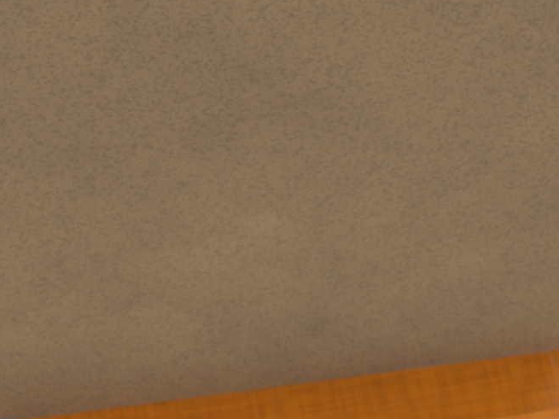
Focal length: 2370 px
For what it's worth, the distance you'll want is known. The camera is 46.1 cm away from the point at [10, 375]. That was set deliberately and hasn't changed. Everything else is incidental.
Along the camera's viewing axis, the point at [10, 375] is 46.1 cm out.
